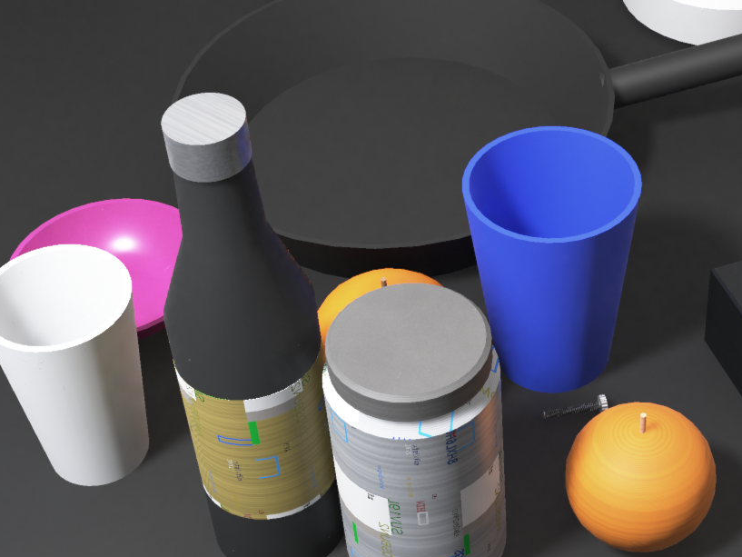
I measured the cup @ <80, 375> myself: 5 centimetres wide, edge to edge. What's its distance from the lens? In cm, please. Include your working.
True size = 5.0 cm (as stated)
Opposite edges: (16, 394), (136, 333)
Size in the image = sqrt((136 - 16)**2 + (394 - 333)**2) = 135 px
Focal length ~ 1670 px
Depth = focal length * true size / size in the image = 1670 * 5.0 / 135 = 61.9 cm
